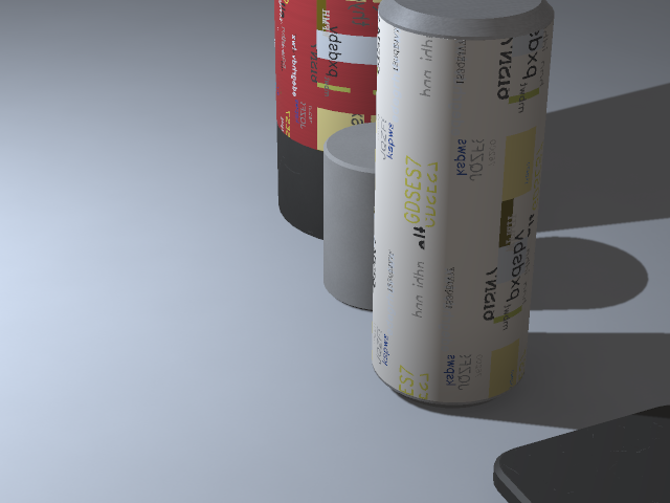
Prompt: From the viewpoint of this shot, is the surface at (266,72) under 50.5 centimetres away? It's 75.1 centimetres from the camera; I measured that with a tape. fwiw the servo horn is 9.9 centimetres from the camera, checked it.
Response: No

